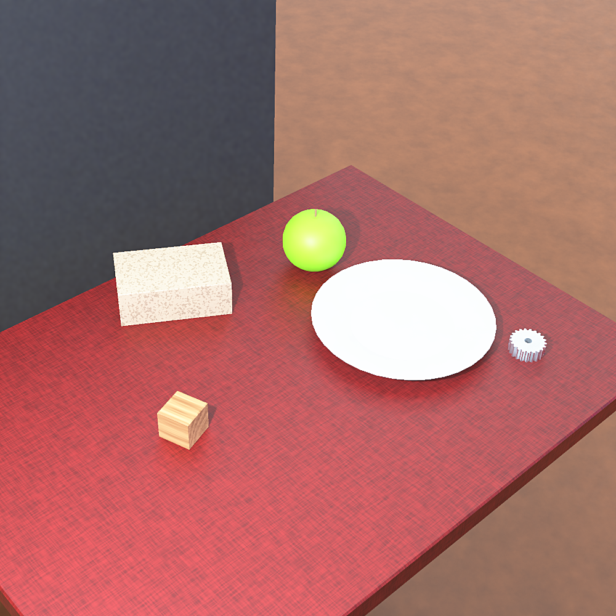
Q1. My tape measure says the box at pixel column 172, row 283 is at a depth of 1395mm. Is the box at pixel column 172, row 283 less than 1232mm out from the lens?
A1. no

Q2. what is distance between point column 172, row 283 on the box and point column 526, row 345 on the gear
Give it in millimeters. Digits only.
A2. 492

